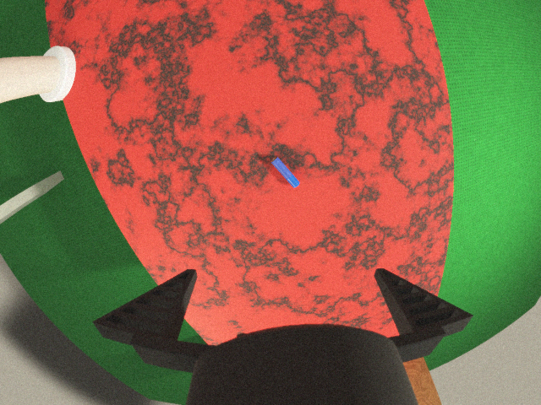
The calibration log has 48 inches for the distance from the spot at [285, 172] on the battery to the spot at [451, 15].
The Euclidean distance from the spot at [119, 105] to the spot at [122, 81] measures 1 inch.
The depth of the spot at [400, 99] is 7 inches.
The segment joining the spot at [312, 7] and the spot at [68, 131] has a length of 51 inches.
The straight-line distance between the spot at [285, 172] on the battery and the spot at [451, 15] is 48 inches.
